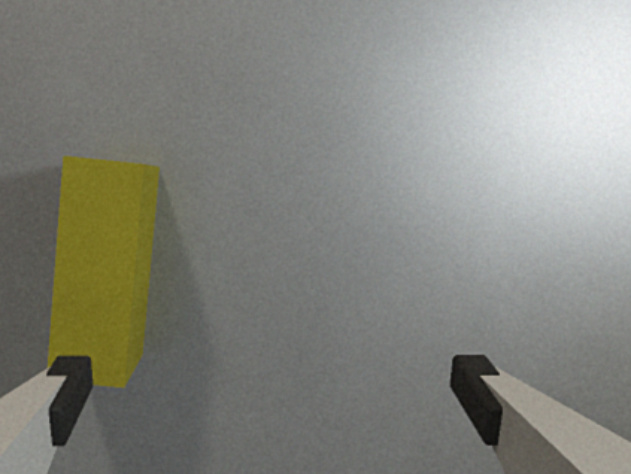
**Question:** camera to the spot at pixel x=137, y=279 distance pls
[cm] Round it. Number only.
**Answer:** 28

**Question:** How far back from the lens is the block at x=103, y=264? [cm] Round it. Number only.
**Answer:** 26

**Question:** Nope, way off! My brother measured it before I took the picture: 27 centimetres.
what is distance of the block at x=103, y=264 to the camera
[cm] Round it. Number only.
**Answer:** 27

